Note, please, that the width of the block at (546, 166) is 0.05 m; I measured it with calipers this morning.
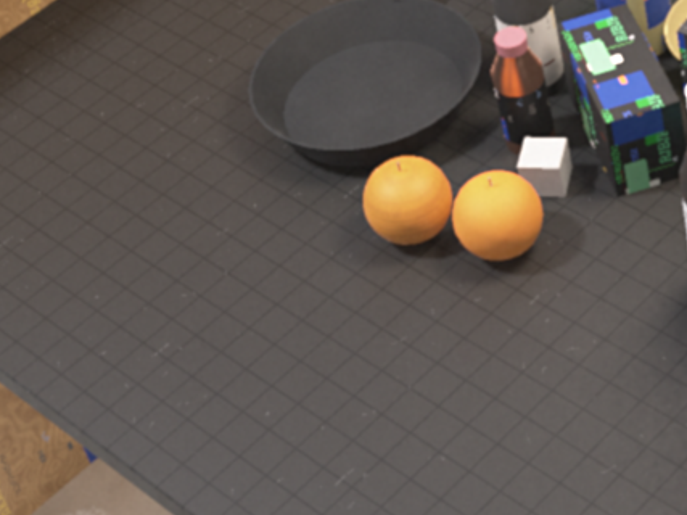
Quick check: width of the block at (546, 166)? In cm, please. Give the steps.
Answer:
Real span ≈ 5.0 cm (given)
So the width is 5.0 cm.
